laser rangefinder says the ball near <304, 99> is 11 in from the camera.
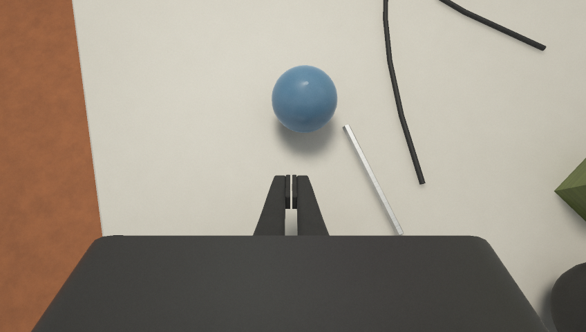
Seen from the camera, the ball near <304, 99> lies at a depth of 11 in.
